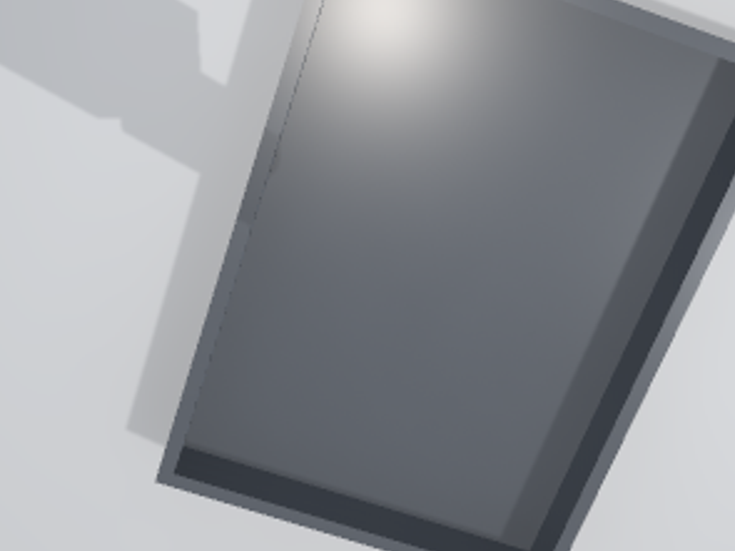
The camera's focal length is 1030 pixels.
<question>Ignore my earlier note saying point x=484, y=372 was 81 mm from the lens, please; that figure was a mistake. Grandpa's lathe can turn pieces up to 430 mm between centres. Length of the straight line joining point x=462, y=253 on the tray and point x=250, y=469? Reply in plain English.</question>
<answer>Straight line: 78 mm.</answer>
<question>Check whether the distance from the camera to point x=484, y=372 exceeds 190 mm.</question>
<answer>Yes</answer>
